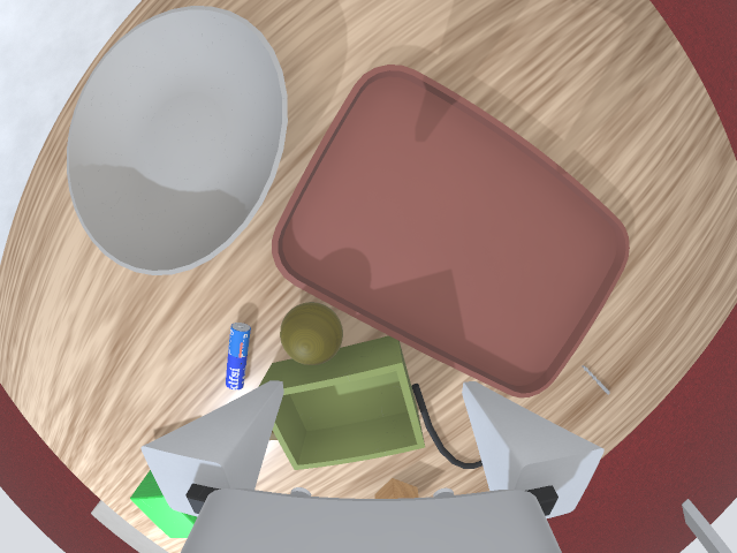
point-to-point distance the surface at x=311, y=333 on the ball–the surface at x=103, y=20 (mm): 473
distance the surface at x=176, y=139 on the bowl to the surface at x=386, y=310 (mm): 188
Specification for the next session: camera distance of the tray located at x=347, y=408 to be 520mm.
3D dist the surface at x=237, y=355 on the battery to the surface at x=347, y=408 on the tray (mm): 89
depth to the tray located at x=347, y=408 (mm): 239
